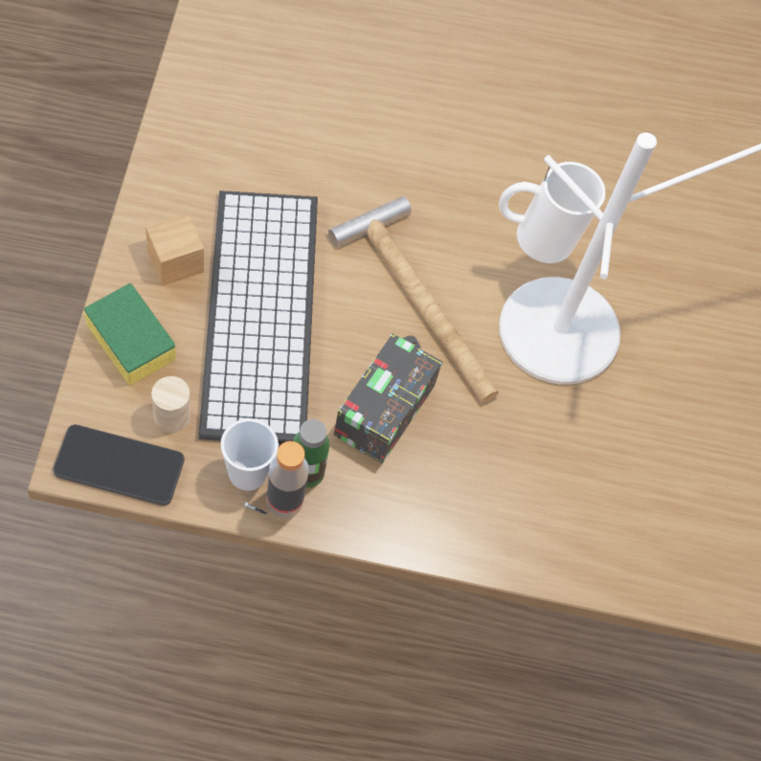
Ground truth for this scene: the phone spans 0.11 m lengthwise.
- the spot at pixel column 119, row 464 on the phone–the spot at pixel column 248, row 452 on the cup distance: 0.12 m
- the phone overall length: 0.11 m
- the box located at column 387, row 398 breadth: 0.06 m
